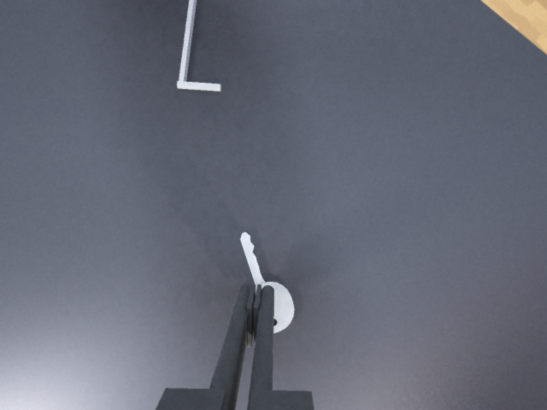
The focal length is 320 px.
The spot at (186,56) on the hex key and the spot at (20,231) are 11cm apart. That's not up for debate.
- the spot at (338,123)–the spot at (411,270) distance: 7.5cm
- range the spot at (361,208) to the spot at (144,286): 10.2cm
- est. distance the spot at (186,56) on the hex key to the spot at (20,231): 11cm
